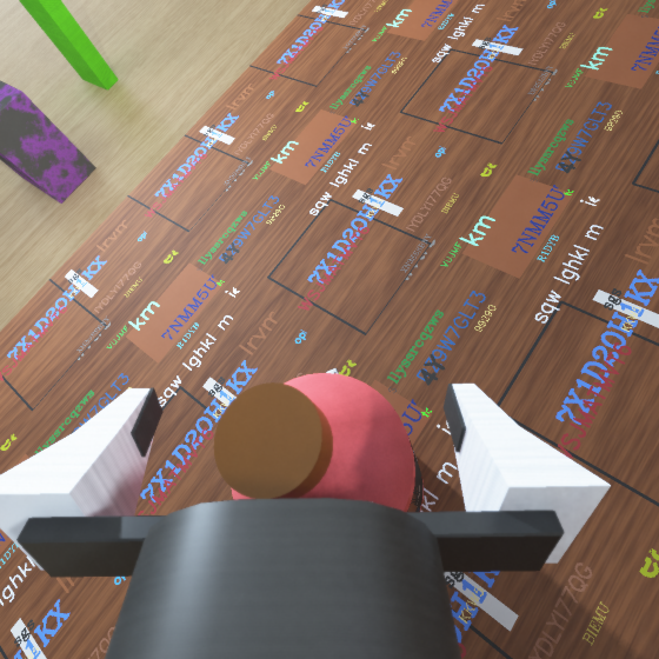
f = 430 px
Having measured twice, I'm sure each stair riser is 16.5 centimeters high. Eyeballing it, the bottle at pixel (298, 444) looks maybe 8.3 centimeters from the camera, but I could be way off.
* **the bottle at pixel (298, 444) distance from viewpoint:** 10.9 centimeters
